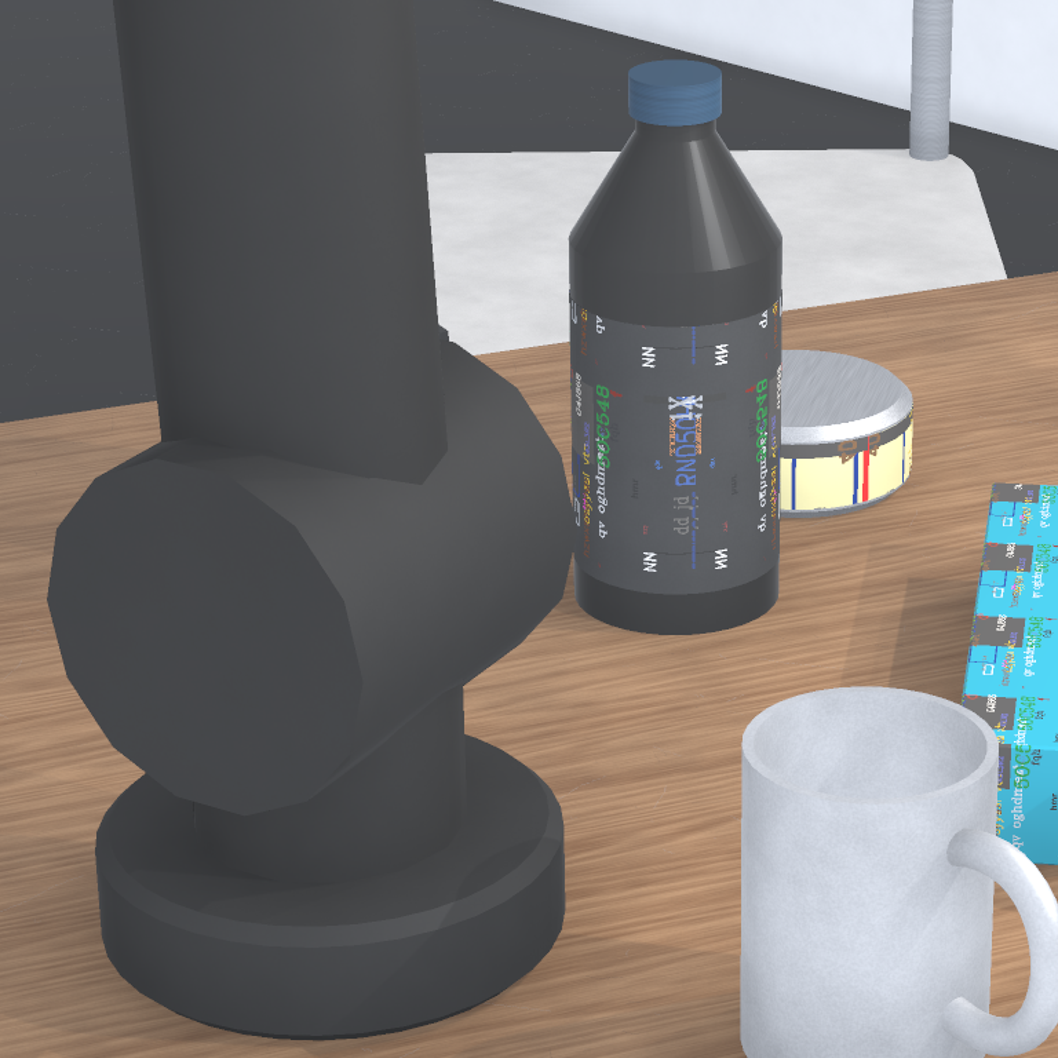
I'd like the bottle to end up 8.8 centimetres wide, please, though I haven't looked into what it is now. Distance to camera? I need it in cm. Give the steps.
Real span ~ 6.8 cm
Edges: (571, 347), (780, 347)
Apparent span = 780 - 571 = 209 px
Focal length ~ 3560 px
Depth = focal length * real span / apparent span = 3560 * 6.8 / 209 = 115.8 cm
